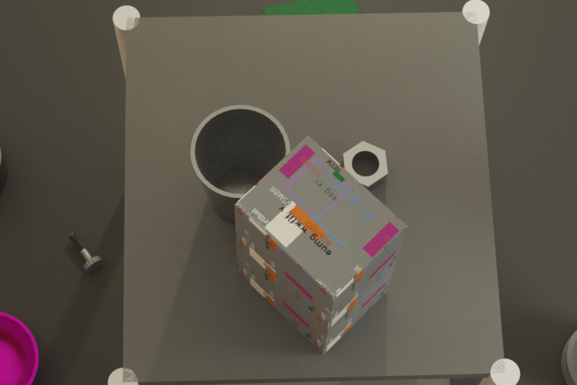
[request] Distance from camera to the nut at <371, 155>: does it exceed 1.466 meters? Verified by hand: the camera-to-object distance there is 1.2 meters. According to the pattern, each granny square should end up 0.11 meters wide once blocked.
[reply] No
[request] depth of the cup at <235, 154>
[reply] 1.18 meters
